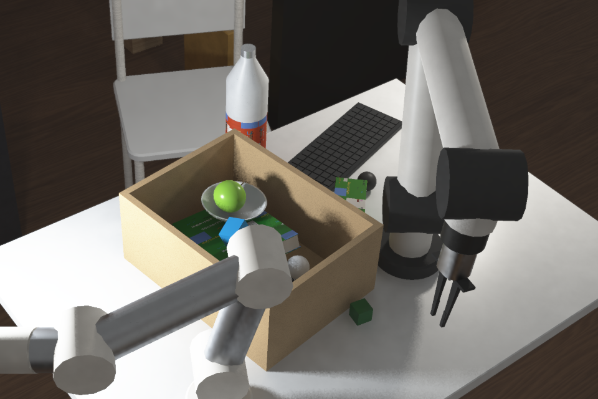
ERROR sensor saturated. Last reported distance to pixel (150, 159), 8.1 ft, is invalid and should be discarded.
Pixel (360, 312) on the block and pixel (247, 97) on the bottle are 1.7 ft apart.
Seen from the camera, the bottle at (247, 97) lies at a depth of 6.9 ft.
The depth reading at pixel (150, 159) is 9.9 ft.
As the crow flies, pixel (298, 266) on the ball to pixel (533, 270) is 1.7 ft.
